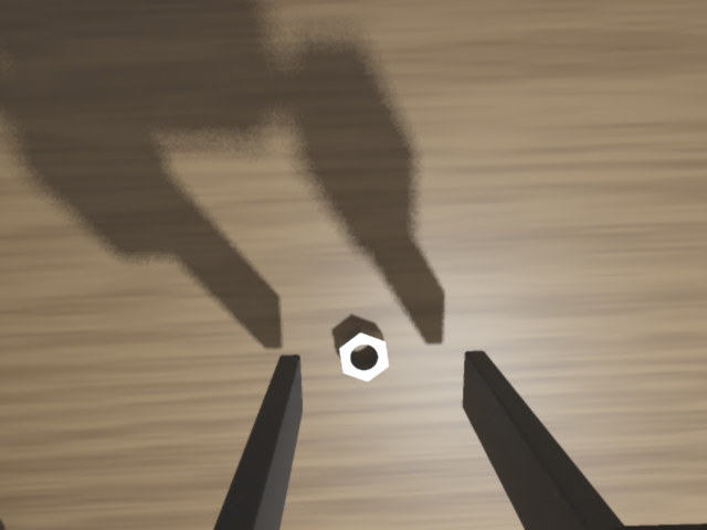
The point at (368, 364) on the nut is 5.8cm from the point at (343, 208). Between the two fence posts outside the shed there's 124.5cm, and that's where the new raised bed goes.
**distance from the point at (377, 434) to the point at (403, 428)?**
1.1cm

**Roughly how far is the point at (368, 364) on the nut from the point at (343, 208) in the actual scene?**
5.8cm

